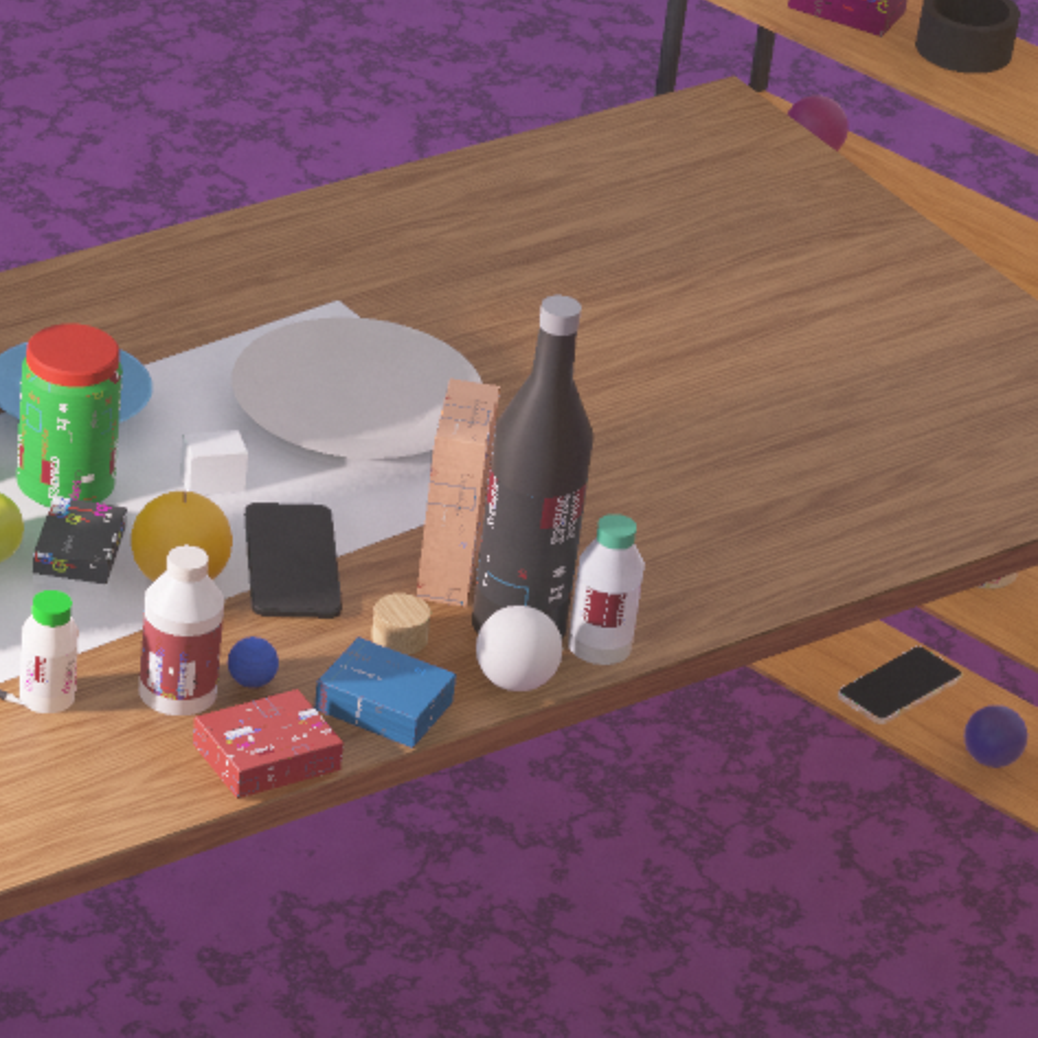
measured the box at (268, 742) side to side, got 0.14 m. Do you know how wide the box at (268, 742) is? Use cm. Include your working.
Physical size ≈ 14.0 cm (as stated)
Answer: 14.0 cm
